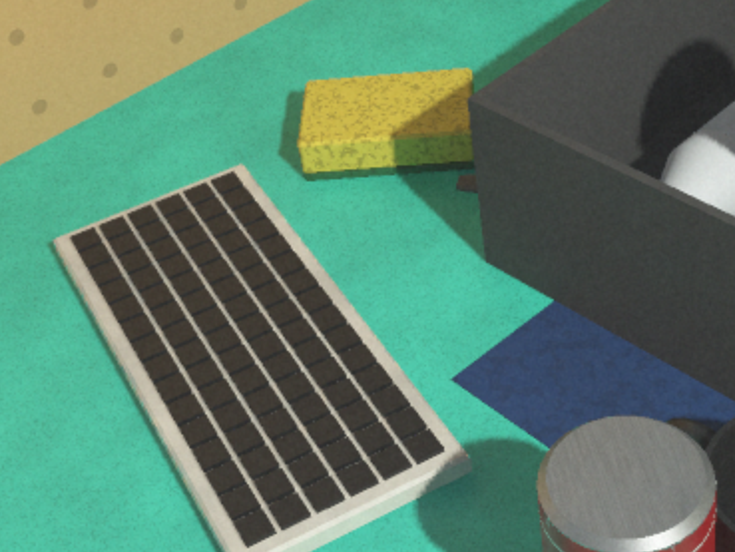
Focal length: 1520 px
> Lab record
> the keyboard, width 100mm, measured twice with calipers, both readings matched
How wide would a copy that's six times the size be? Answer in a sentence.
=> That comes to 600mm.
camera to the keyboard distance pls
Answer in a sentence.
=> The distance from the camera to the keyboard is 651mm.
